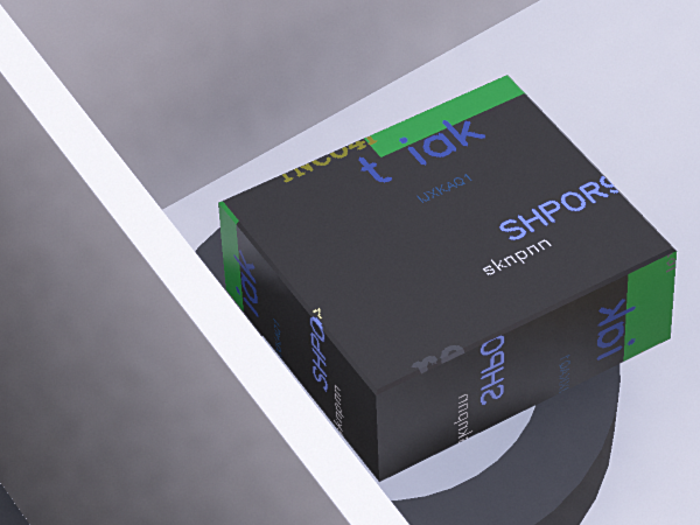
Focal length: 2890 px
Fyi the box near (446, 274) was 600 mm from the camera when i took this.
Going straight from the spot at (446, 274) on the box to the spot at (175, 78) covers 87 mm.
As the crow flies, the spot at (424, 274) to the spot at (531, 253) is 23 mm.
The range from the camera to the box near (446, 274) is 600 mm.
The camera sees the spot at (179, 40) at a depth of 637 mm.
